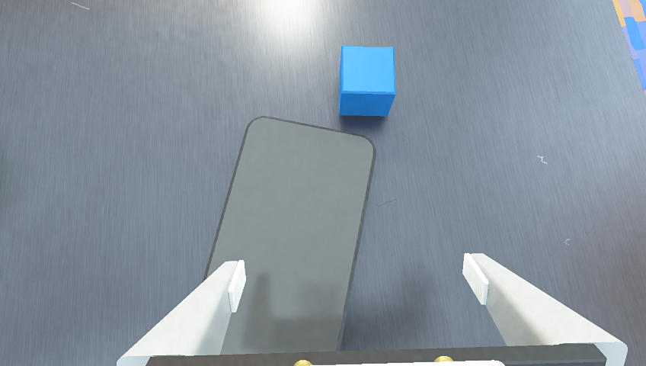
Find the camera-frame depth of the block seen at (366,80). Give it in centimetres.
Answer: approx. 20.8 centimetres
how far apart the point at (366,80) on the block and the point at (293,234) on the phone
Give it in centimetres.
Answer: approx. 8.7 centimetres
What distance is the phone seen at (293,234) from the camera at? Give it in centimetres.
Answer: approx. 20.6 centimetres
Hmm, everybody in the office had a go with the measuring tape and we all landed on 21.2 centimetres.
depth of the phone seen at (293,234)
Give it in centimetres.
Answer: 21.2 centimetres
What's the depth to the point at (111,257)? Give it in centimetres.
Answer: approx. 21.7 centimetres
